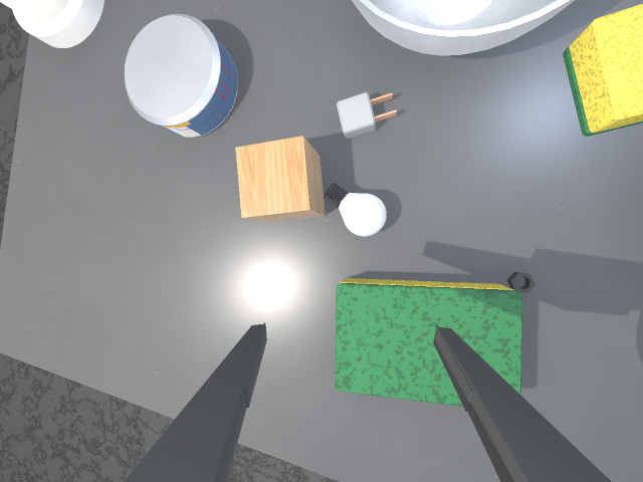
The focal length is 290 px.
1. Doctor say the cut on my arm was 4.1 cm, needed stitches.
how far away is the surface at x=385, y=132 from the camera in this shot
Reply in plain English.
It's roughly 22.1 cm from the lens.
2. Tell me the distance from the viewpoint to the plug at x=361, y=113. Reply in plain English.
Its depth is about 20.8 cm.
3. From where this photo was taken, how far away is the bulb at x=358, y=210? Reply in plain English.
The camera is 19.6 cm from the bulb at x=358, y=210.
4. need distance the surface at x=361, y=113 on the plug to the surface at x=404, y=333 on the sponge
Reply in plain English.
That's roughly 15.4 cm.
